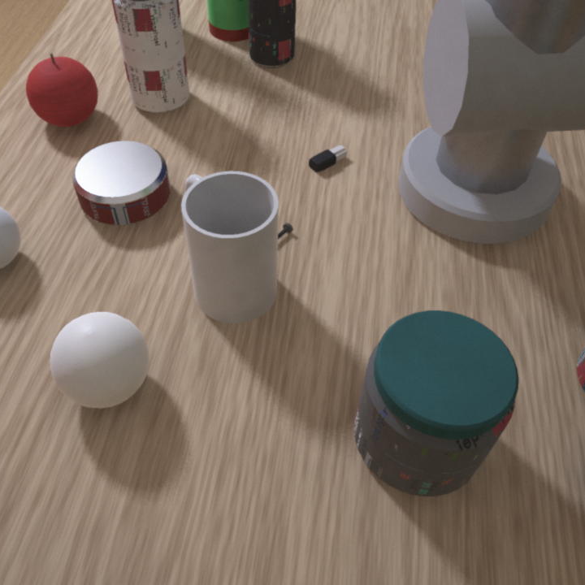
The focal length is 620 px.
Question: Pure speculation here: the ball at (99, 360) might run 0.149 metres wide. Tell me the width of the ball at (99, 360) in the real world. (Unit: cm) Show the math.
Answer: Depth ≈ 41.5 cm
Edges: (50, 359), (149, 359)
Apparent span = 149 - 50 = 99 px
Actual span = depth × apparent span / focal length = 41.5 × 99 / 620 = 6.6 cm
